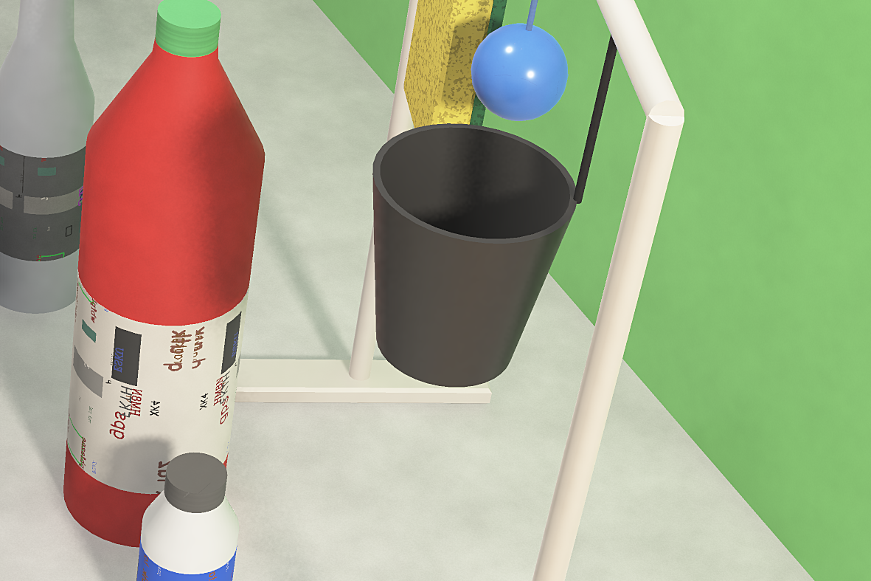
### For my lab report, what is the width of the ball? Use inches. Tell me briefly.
The ball has a width of 1.6 inches.

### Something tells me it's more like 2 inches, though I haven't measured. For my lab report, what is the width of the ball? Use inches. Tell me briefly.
The width across the ball works out to 1.6 inches.

